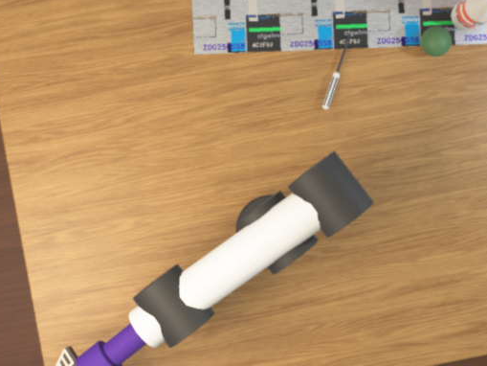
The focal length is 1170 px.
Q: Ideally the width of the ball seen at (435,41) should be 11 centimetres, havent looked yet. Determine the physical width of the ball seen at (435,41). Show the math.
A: Depth ~ 218.2 cm
Edges: (421, 41), (451, 41)
Size in pixels = 451 - 421 = 30 px
Real size = depth * size in pixels / focal length = 218.2 * 30 / 1170 = 5.6 cm
